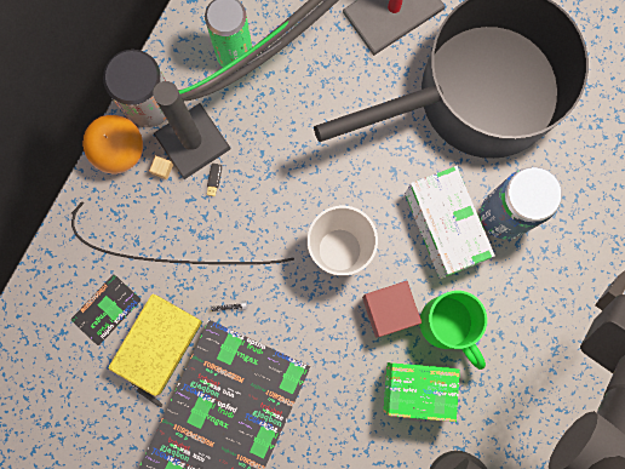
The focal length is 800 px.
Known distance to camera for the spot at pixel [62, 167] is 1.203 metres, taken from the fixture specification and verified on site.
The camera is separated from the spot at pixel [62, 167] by 1.203 metres.
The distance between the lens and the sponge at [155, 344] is 0.813 metres.
